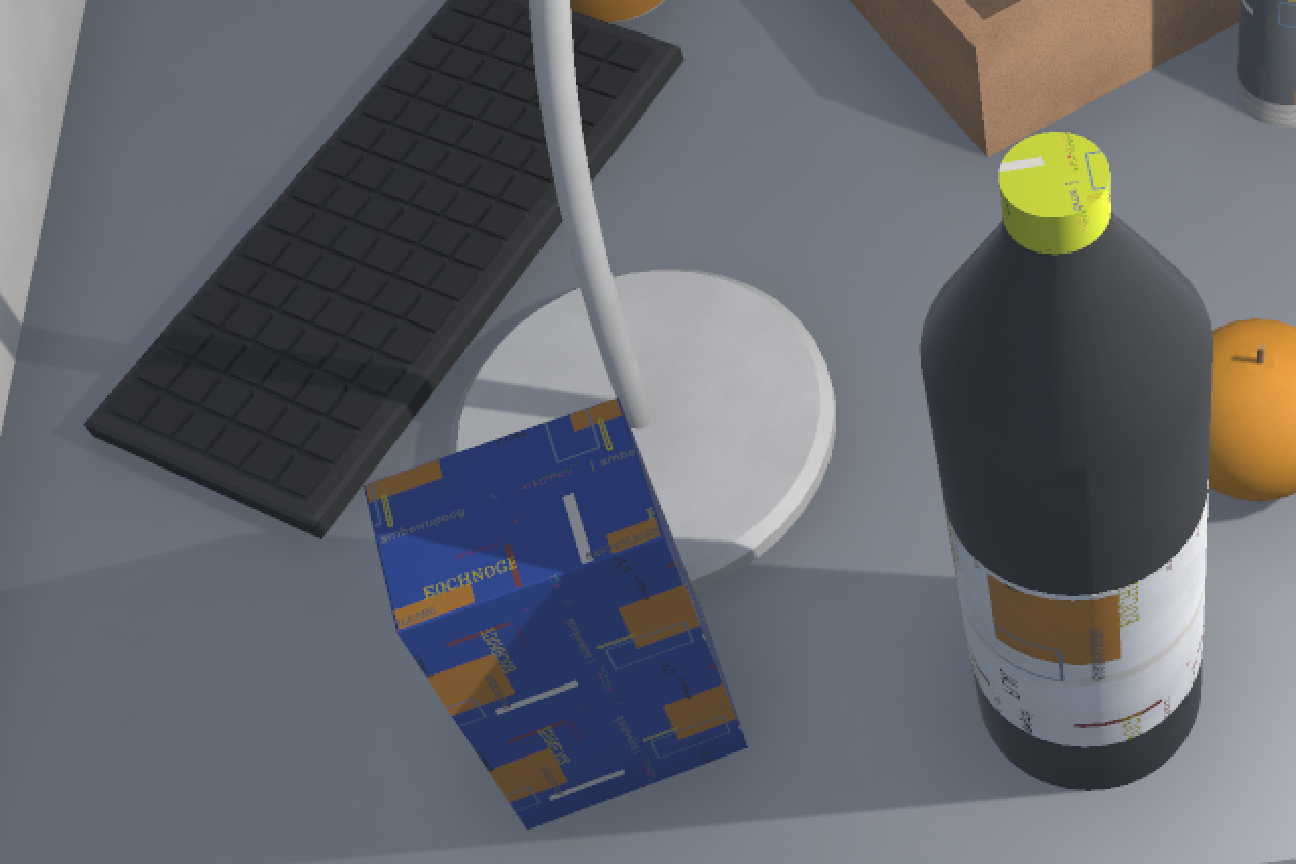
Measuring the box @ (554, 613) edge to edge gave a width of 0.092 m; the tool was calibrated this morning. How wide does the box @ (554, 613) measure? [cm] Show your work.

Physical size = 9.2 cm, as given
No estimate is needed, so the answer is 9.2 cm.
